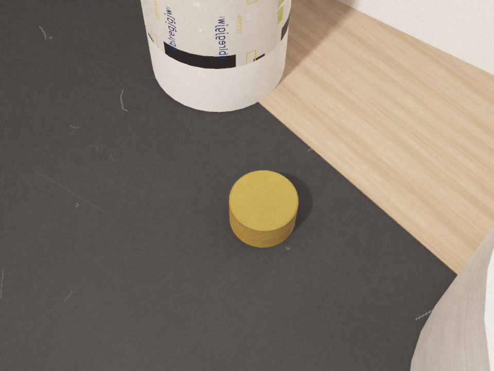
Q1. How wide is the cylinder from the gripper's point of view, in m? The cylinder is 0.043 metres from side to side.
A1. 0.043 metres.

